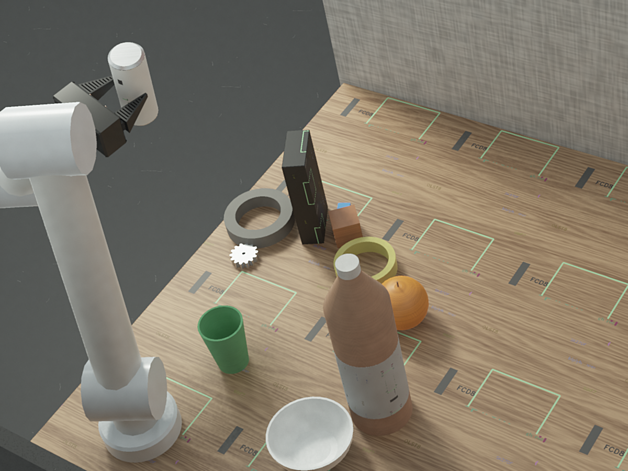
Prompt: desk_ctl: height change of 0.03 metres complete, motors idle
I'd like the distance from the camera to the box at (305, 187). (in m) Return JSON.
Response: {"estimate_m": 2.05}

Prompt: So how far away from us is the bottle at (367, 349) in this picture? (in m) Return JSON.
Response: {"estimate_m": 1.73}

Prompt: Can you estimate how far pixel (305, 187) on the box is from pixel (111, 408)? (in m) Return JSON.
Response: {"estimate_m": 0.46}

